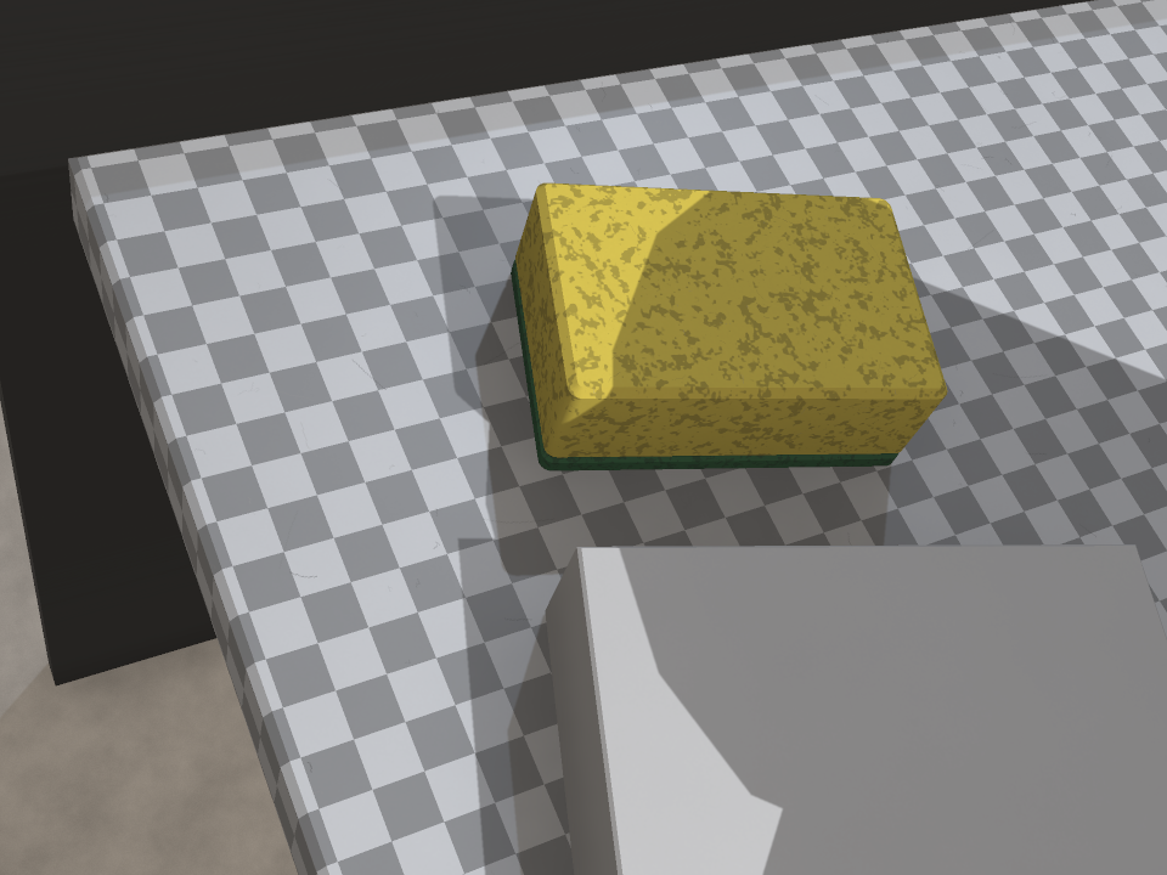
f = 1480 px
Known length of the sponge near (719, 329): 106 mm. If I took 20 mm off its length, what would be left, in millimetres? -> 86 mm.
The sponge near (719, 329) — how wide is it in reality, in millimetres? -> 73 mm.
